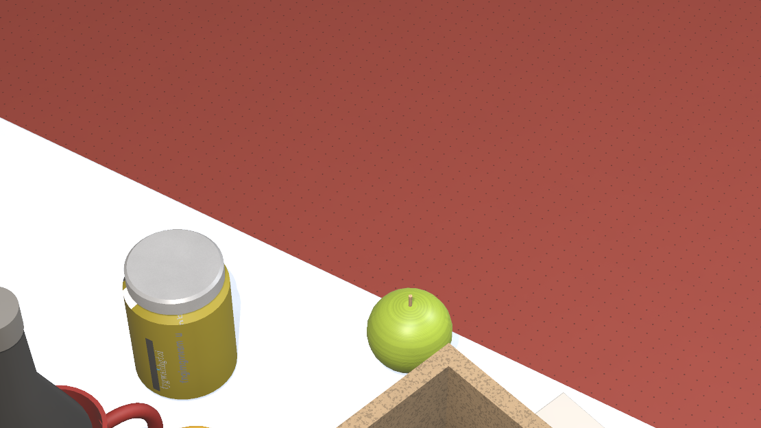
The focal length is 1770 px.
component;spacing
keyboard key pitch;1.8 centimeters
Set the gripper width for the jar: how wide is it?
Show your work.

Distance ≈ 117.4 cm
Edge pixels: (127, 322), (232, 305)
Size in pixels = √((232 − 127)² + (322 − 305)²) = 106 px
Actual size = distance × size in pixels ÷ focal length = 117.4 × 106 ÷ 1770 = 7.0 cm
